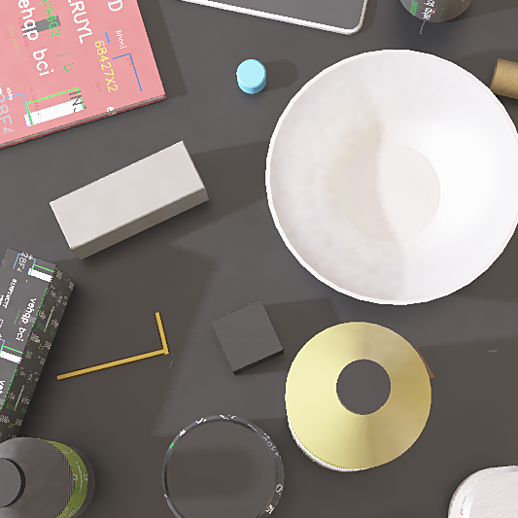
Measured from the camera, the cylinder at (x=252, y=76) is 118.4 cm away.
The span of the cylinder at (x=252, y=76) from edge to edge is 2.2 cm.
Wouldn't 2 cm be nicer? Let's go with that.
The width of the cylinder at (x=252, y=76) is 2.2 cm.
